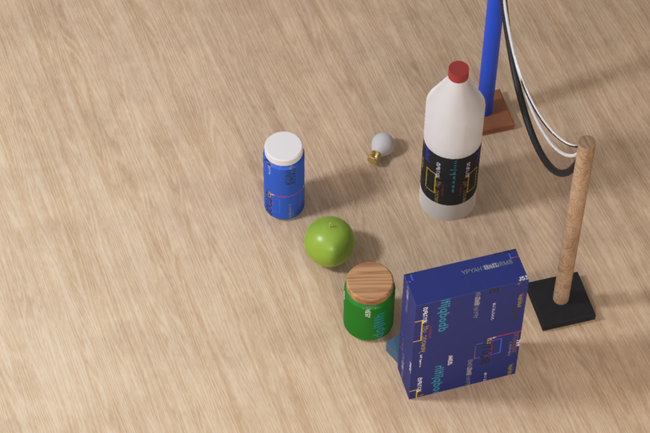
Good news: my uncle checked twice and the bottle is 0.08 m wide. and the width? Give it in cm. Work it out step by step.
Physical span ≈ 8.0 cm, as given
No estimate is needed, so the answer is 8.0 cm.
